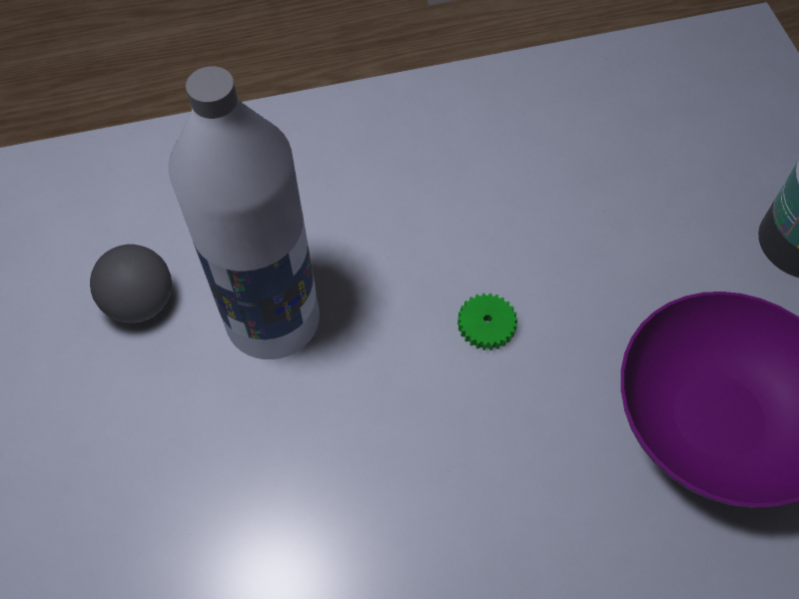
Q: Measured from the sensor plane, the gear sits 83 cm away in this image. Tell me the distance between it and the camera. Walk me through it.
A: Distance ≈ 83.0 cm, as given
There's nothing to calculate: the depth is 83.0 cm.
